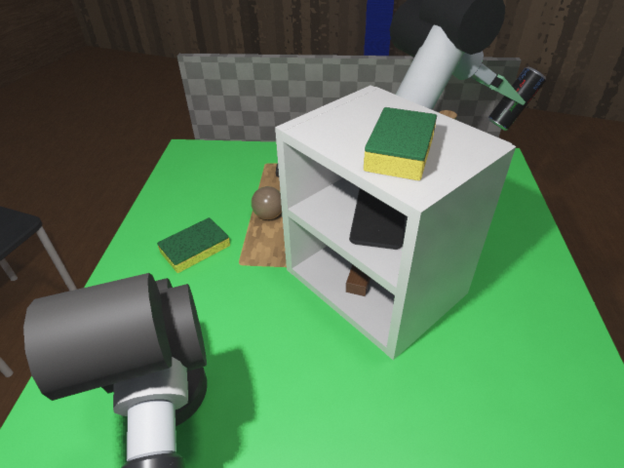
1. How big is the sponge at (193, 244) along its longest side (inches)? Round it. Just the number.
5
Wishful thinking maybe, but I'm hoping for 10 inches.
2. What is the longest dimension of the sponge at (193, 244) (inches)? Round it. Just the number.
5
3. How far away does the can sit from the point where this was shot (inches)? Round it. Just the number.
39
